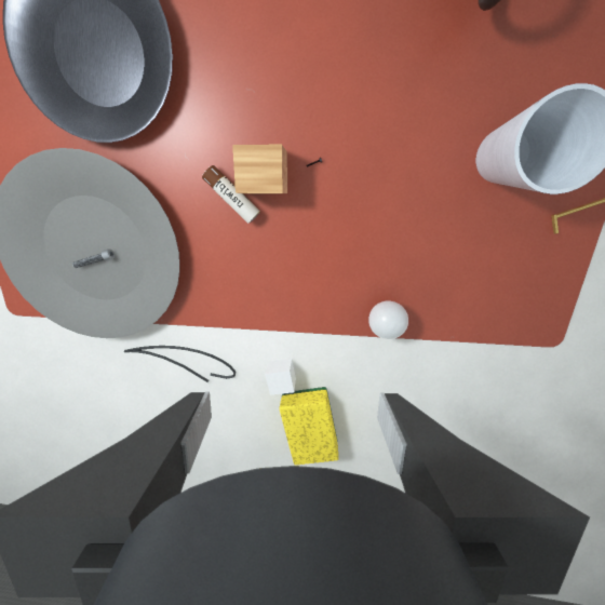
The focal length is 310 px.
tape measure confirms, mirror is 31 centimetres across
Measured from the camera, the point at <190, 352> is 40.4 centimetres away.
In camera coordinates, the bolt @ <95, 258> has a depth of 35.3 centimetres.
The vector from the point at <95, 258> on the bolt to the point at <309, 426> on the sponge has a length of 32 centimetres.
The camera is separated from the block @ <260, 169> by 28.4 centimetres.
